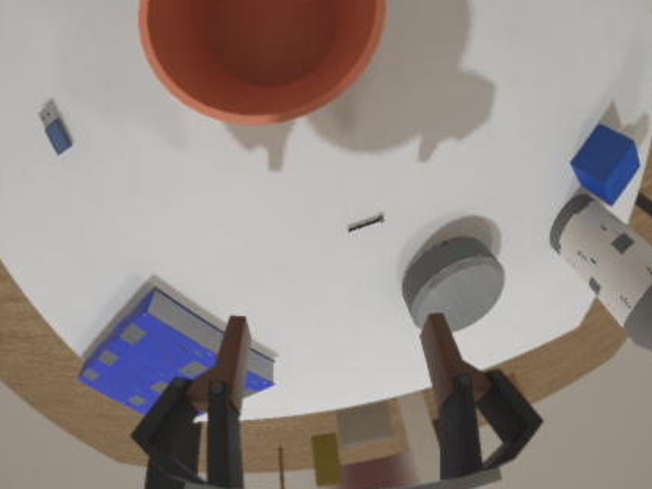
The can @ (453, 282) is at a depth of 8.2 inches.
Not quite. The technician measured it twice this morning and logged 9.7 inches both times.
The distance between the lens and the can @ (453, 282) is 9.7 inches.
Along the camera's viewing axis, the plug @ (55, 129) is 6.2 inches out.
